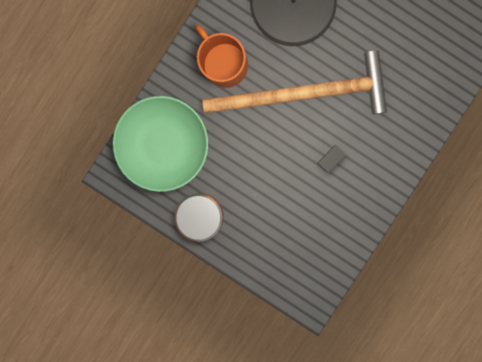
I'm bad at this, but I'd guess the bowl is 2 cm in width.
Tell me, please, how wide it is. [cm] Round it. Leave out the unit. 17
